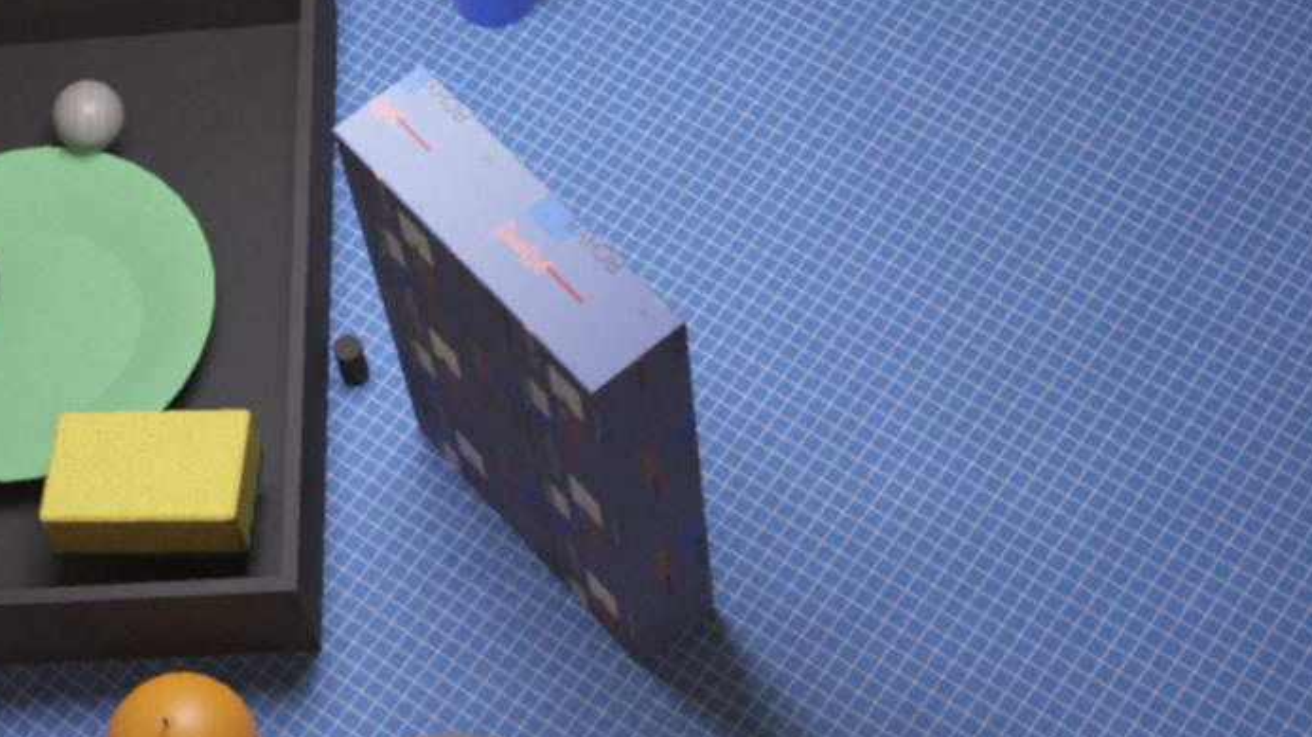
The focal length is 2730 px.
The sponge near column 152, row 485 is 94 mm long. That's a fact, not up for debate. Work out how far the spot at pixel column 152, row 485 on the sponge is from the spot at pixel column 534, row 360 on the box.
248 mm
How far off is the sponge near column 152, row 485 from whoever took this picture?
1198 mm from the camera.
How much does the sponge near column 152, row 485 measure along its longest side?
From what you told me, 94 mm.
